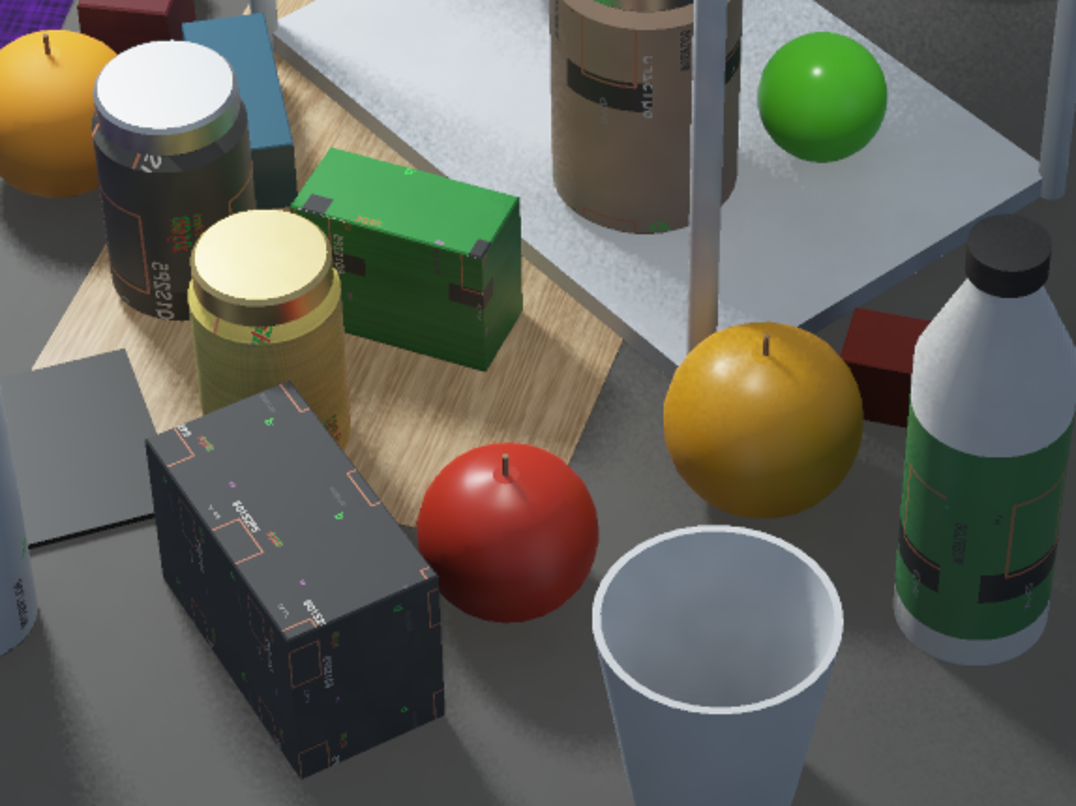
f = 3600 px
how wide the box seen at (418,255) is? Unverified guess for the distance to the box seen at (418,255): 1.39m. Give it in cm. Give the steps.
Depth: about 150.1 cm
Edges: (329, 238), (522, 290)
Size in the image = sqrt((522 - 329)^2 + (290 - 238)^2) = 200 px
Actual size = depth * size in the image / focal length = 150.1 * 200 / 3600 = 8.3 cm
